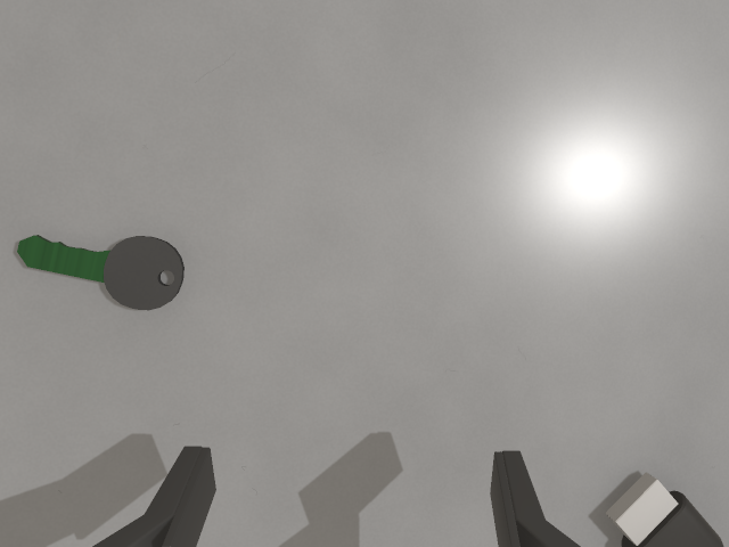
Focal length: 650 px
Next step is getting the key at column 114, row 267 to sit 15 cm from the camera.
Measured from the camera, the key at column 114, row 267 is 16.8 cm away.
